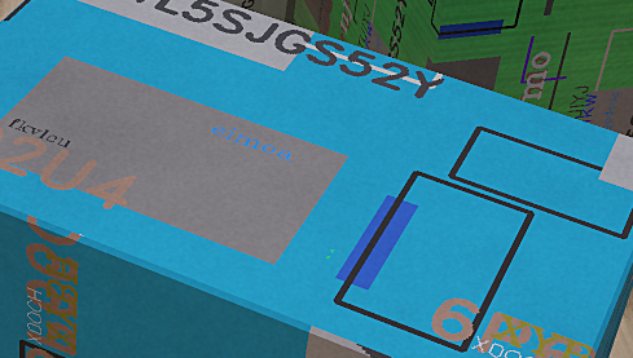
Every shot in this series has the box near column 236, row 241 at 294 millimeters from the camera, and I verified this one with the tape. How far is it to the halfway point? That would be 147 millimeters.
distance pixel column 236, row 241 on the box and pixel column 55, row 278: It comes to 37 millimeters.
